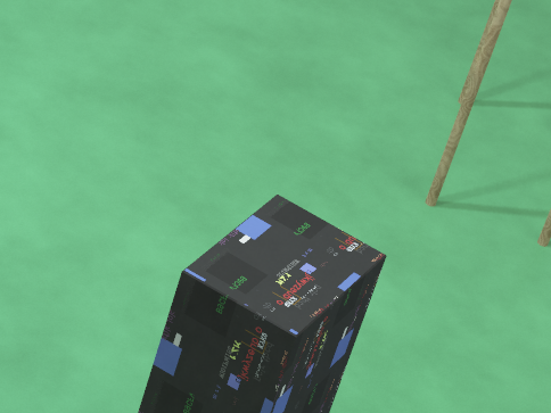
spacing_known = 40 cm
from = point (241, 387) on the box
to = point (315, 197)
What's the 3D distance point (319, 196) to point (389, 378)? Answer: 18 cm
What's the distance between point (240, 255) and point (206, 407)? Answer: 8 cm
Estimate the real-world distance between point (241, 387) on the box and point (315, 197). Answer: 40 cm
